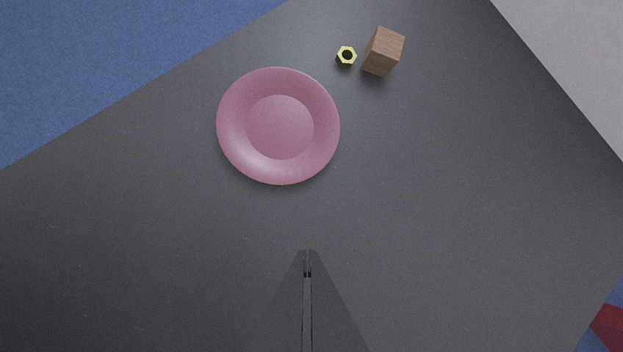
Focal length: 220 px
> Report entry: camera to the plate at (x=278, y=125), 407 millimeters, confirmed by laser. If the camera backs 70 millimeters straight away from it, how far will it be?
477 millimeters.
